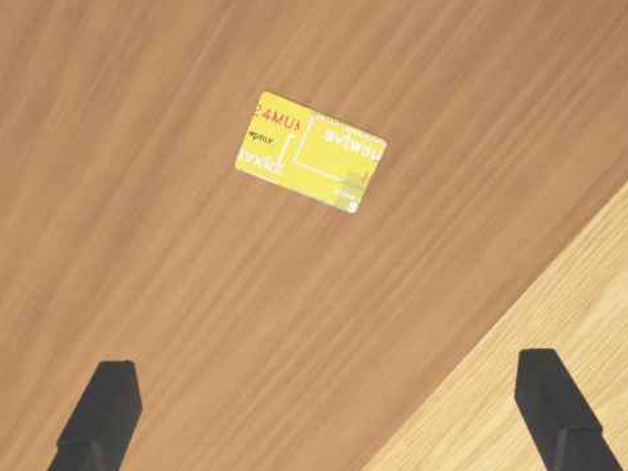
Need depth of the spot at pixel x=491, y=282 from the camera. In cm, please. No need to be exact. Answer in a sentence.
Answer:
The depth is 42 centimeters.
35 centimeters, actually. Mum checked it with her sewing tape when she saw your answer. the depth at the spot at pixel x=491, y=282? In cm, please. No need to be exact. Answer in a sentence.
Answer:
The camera is 35 centimeters from the spot at pixel x=491, y=282.
